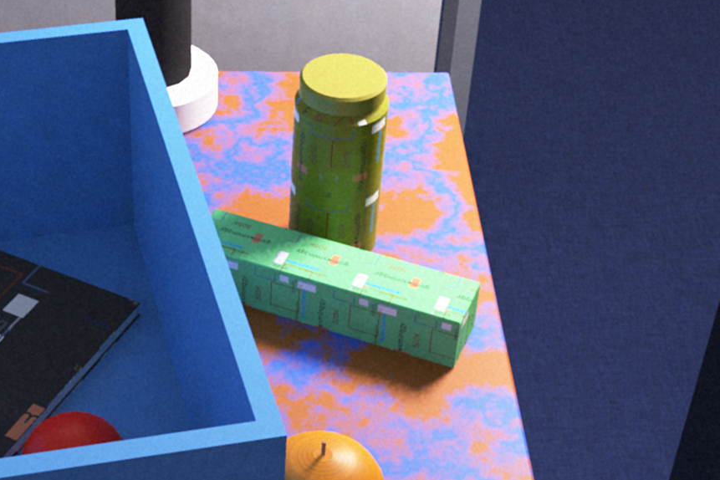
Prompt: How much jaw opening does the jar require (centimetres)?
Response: ~6.3 cm

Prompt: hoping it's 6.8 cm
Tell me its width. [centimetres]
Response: ~6.3 cm

